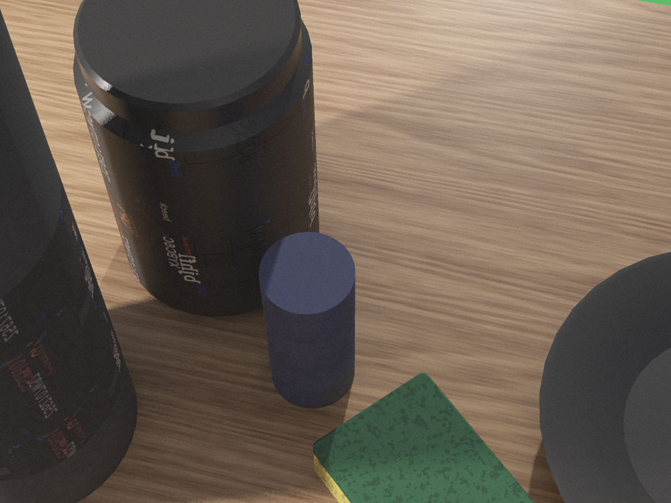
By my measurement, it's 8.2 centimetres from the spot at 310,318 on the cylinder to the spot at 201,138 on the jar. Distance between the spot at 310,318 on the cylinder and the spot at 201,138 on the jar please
8.2 centimetres
